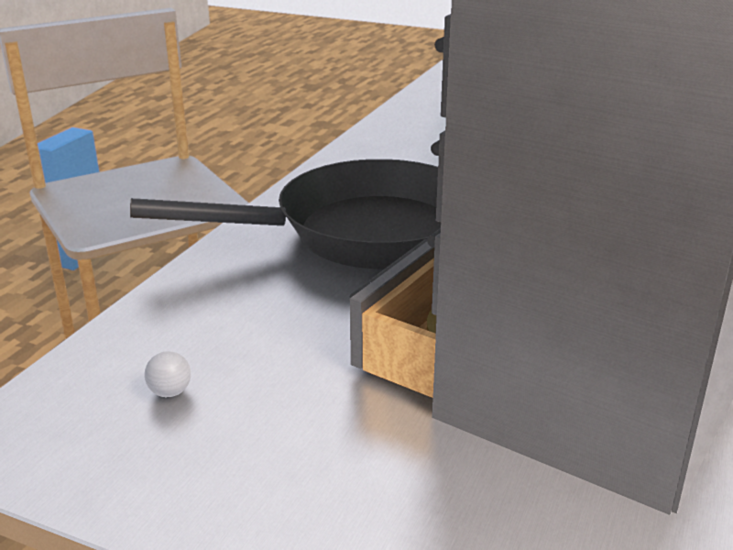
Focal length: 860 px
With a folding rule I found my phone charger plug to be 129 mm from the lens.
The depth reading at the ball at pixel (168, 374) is 732 mm.
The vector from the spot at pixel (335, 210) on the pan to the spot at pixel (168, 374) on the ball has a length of 409 mm.
